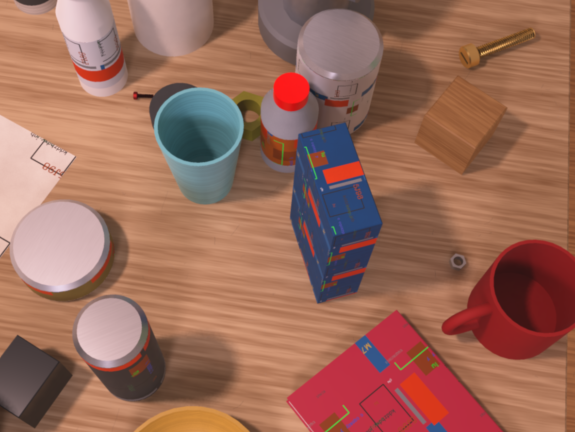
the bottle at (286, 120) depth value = 70 centimetres
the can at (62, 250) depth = 70 centimetres
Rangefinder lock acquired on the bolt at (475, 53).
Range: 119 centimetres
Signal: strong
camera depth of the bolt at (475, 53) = 119 centimetres
